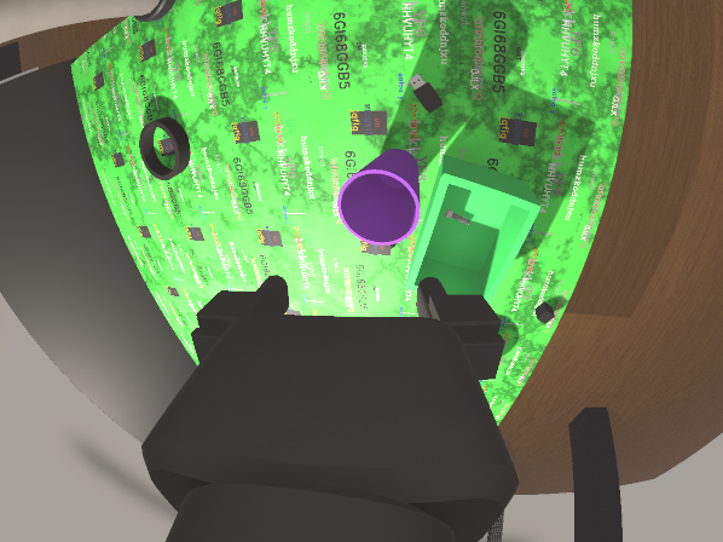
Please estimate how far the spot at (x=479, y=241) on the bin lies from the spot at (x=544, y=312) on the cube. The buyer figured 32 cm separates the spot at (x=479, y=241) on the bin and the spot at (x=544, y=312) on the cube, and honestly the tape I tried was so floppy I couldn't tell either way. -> Roughly 14.1 cm.
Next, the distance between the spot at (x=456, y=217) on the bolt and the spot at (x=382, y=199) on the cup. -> It comes to 8.5 cm.
